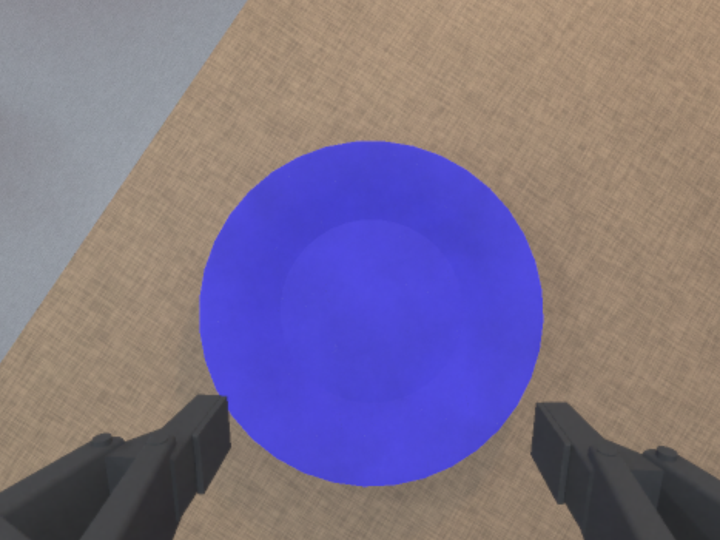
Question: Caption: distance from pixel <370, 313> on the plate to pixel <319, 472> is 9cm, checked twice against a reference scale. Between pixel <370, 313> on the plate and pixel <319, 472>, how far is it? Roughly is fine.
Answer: 9cm.

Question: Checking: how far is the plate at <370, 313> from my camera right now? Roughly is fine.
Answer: 26cm.

